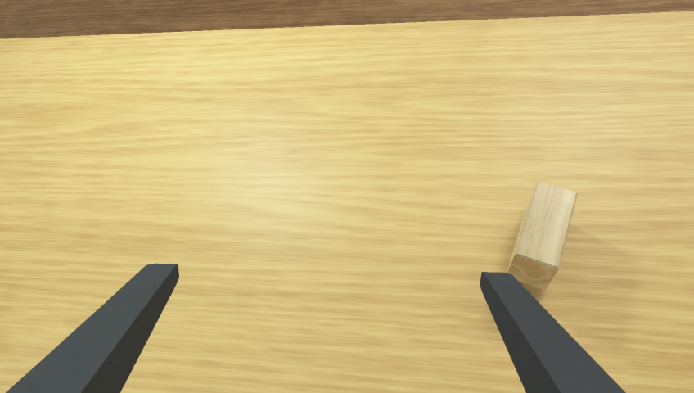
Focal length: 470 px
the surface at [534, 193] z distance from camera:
15 inches.
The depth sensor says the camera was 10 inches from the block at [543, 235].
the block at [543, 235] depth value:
10 inches.
